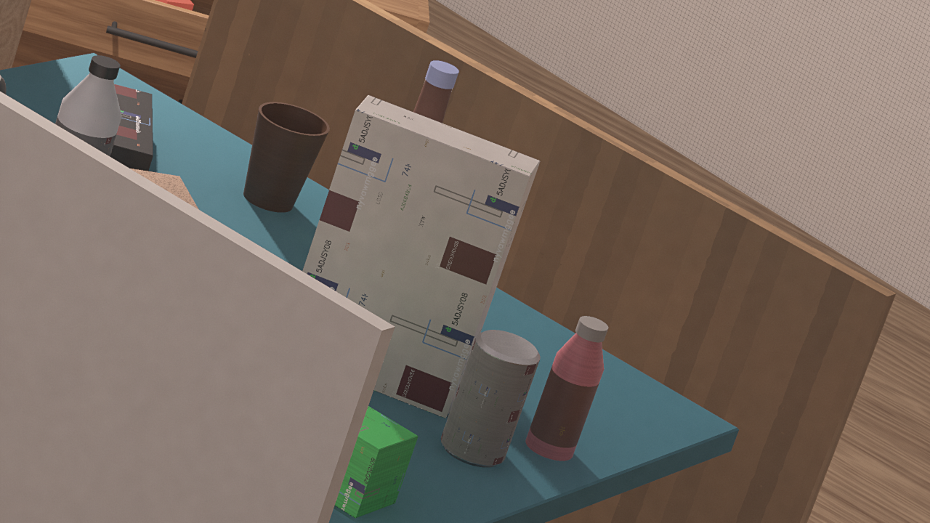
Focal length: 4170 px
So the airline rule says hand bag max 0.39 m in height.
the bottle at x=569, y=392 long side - 0.15 m
